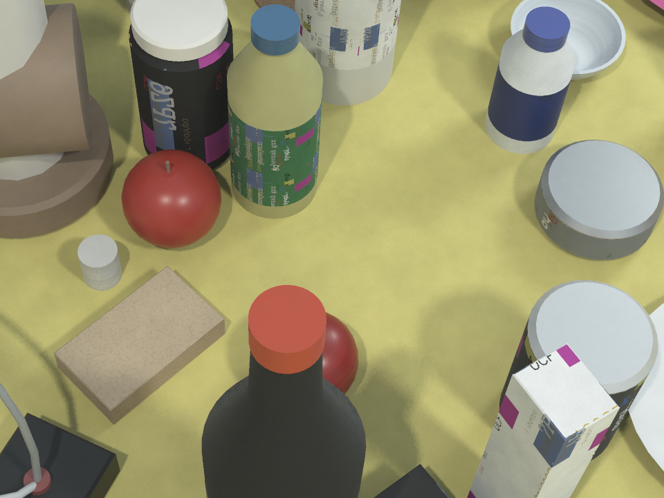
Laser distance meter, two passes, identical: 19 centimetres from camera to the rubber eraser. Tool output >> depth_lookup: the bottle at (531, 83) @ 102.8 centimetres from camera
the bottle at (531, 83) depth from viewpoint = 102.8 centimetres
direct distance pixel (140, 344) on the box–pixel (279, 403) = 36.7 centimetres
